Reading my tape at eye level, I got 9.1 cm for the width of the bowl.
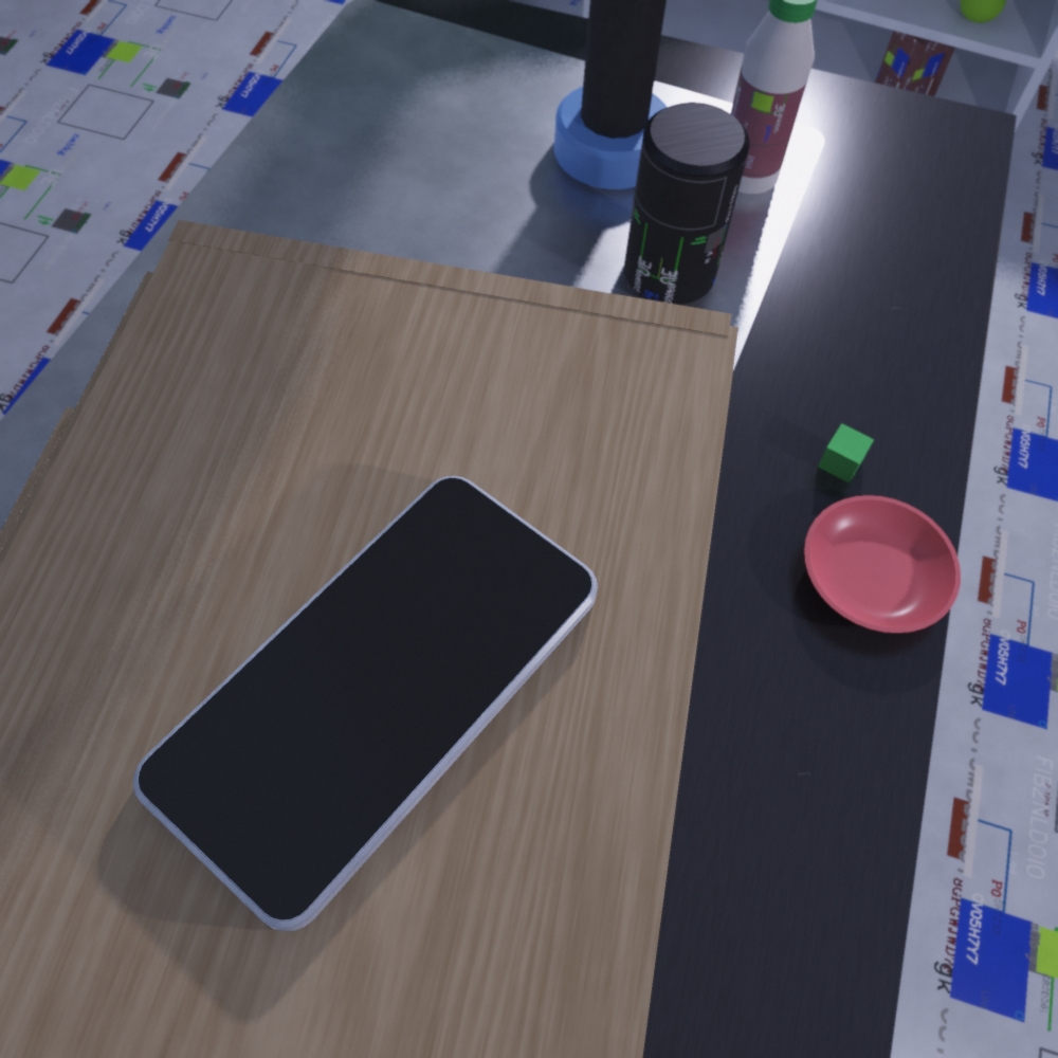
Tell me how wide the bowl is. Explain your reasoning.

Real size = 9.1 cm, as given
So the width is 9.1 cm.
